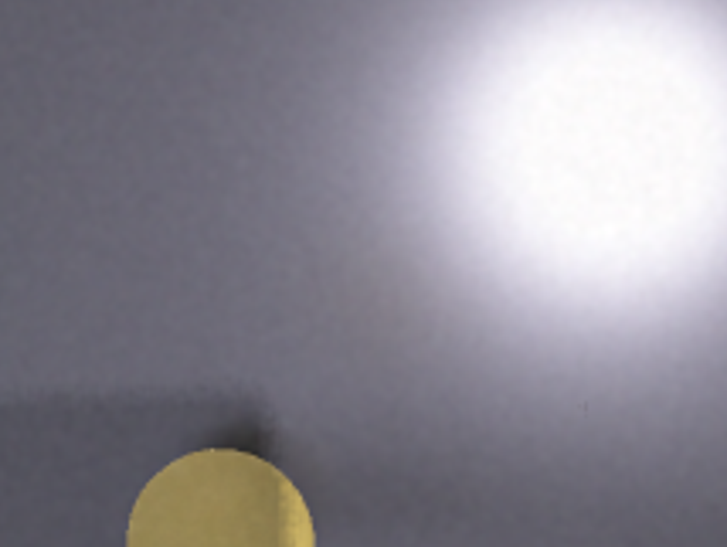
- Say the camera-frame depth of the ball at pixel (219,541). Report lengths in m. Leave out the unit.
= 0.158
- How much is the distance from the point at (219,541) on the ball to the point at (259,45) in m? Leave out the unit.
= 0.112
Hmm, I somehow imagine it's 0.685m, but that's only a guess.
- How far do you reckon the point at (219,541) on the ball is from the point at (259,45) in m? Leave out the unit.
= 0.112
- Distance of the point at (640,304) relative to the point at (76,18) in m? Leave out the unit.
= 0.149
